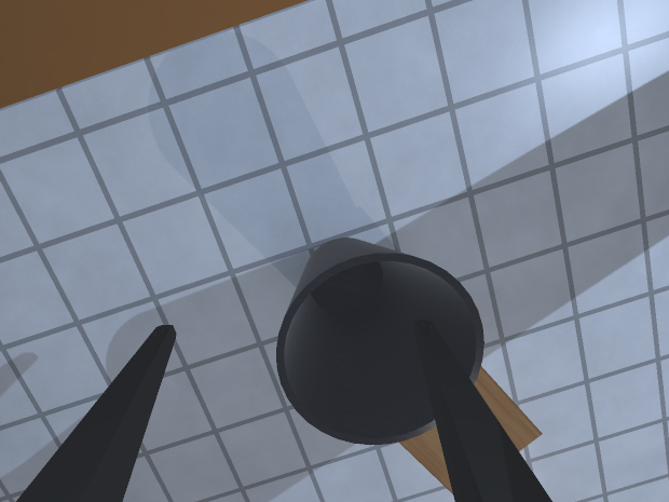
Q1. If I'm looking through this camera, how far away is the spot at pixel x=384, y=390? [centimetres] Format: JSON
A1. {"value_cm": 16.1}

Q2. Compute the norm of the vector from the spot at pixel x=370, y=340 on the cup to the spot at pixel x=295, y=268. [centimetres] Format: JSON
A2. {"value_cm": 6.6}

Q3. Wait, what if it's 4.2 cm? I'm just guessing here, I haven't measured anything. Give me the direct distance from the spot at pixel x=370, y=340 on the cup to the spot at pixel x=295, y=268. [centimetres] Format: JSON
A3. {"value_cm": 6.6}

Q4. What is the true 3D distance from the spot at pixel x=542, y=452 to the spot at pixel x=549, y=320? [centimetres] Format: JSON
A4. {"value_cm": 11}

